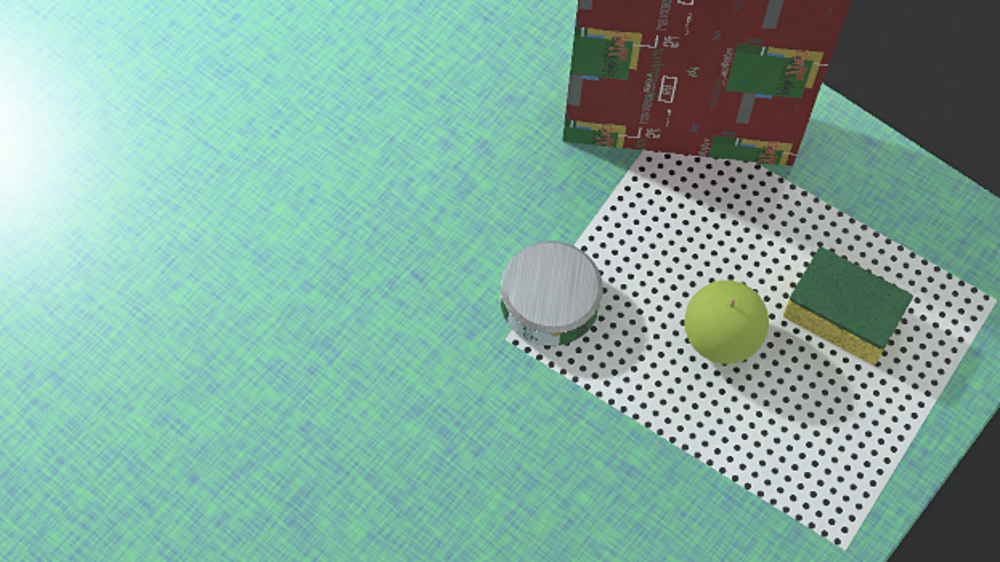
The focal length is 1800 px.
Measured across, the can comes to 0.08 m.
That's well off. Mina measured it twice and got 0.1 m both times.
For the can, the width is 0.1 m.
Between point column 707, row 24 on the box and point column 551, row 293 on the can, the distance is 0.31 m.
